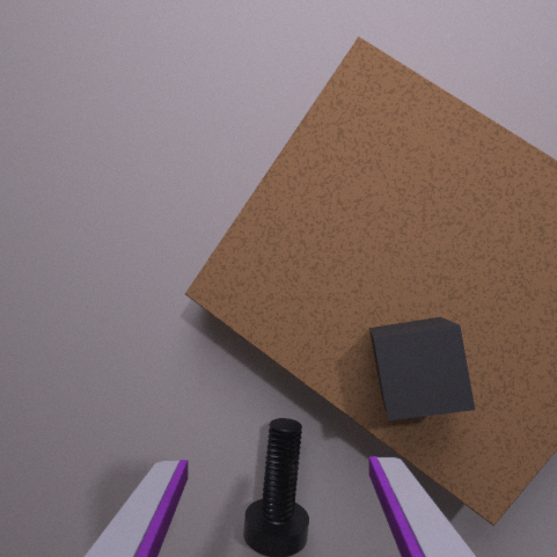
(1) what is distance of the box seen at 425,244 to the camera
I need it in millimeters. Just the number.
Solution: 205
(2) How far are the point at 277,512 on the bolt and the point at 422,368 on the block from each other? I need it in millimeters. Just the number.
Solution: 126
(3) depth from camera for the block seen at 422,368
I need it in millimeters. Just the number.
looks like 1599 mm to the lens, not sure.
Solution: 170
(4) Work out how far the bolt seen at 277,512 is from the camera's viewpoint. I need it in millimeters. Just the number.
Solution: 225
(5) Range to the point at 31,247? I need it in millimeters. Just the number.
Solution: 283
